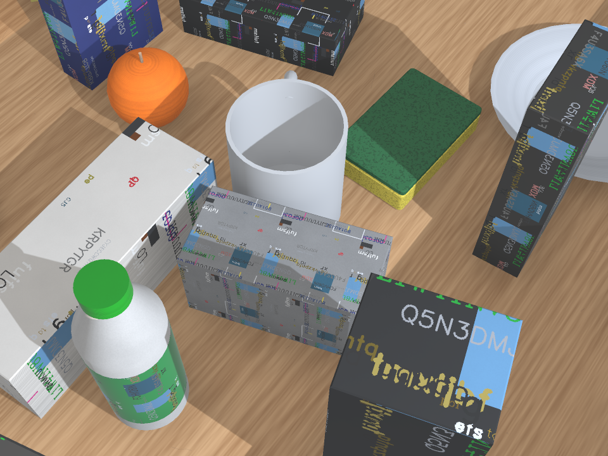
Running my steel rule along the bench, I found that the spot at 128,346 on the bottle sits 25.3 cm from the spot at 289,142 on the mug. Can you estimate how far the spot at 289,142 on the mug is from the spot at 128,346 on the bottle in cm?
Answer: You said it's 25.3 cm.
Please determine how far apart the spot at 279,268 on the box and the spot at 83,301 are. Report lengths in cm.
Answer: 15.3 cm
